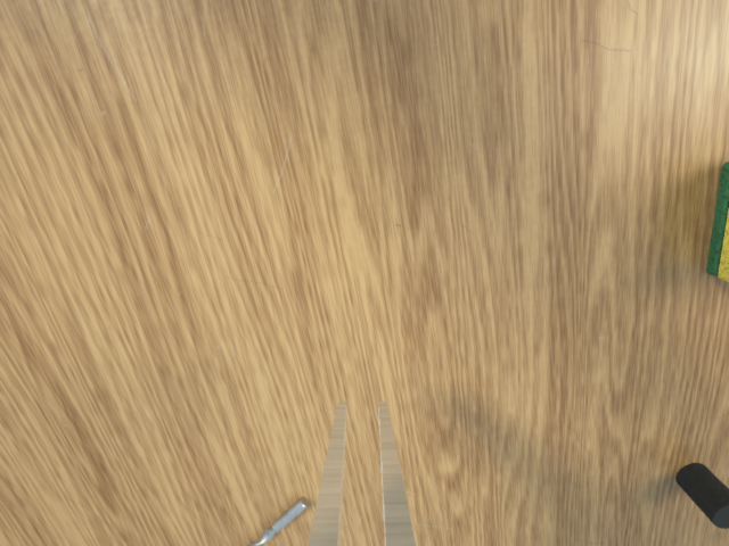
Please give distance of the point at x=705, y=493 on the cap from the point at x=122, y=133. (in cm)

35.7 centimetres

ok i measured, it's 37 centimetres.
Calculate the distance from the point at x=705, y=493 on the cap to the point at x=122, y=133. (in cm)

37 centimetres

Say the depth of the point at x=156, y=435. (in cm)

24.1 centimetres

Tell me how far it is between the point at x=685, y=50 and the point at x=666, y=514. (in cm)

28.5 centimetres

